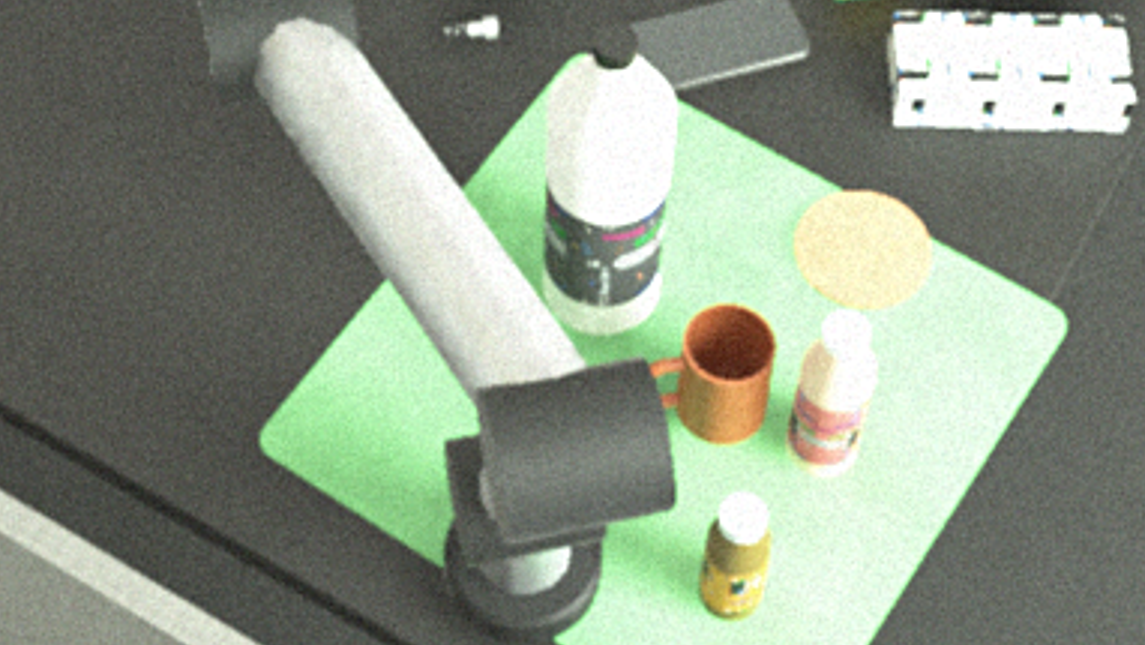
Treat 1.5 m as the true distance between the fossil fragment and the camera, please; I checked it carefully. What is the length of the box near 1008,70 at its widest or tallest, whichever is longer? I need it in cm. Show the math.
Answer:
Distance from the camera ≈ 191.3 cm
Edge pixels: (891, 68), (1127, 73)
Span in the image = √((1127 - 891)² + (73 - 68)²) = 236 px
Focal length ≈ 2420 px
Real span = distance from the camera · span in the image / focal length = 191.3 · 236 / 2420 = 18.7 cm
